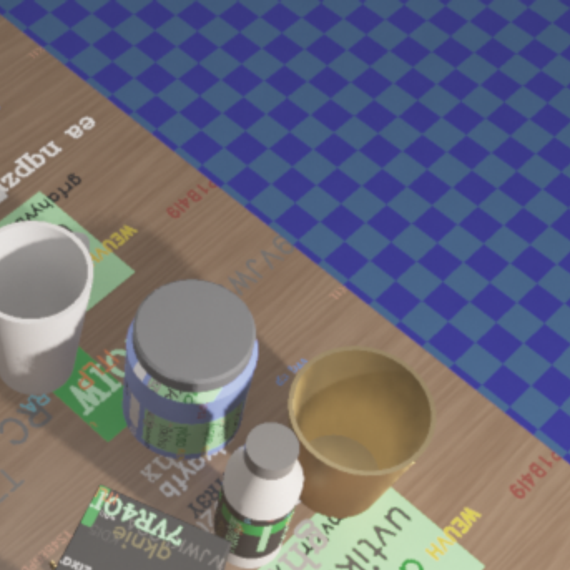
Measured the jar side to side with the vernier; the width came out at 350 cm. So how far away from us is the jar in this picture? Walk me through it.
350 cm can't be right, so I'll go by the picture.
Real size ≈ 7.8 cm
Endpoints: (124, 364), (252, 374)
Size in pixels = √((252 − 124)² + (374 − 364)²) = 128 px
Focal length ≈ 1340 px
Distance = focal length × real size ÷ size in pixels = 1340 × 7.8 ÷ 128 = 81.7 cm
